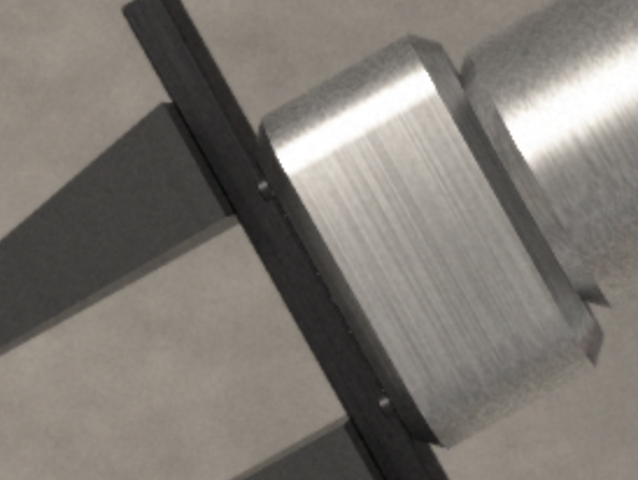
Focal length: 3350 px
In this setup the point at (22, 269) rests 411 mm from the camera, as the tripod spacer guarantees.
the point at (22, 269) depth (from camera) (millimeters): 411
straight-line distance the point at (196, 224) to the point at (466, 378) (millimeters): 38
